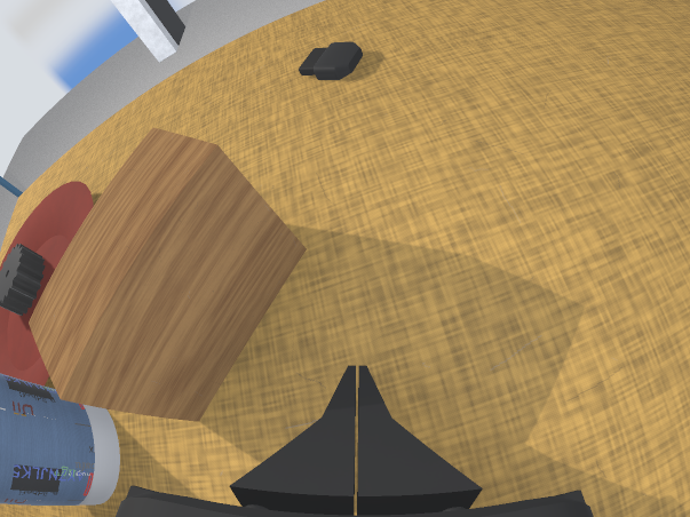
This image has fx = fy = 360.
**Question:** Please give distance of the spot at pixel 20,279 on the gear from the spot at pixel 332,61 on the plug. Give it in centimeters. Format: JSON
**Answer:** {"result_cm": 25.4}

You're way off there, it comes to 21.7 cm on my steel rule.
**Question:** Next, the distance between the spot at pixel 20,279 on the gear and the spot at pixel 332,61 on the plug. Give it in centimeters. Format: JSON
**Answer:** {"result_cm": 21.7}

